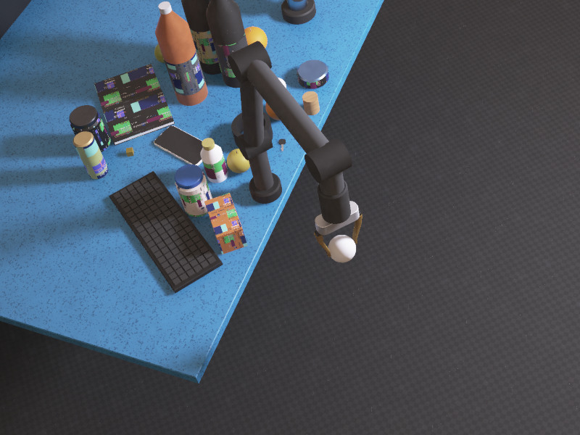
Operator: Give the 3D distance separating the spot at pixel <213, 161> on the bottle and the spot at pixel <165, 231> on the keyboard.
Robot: Approx. 0.21 meters.
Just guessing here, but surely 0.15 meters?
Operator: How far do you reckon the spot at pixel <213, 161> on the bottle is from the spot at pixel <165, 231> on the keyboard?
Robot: Approx. 0.21 meters.
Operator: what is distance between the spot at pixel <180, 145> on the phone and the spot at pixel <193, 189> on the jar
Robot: Approx. 0.27 meters.
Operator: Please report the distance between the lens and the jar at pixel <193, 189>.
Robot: Approx. 2.07 meters.
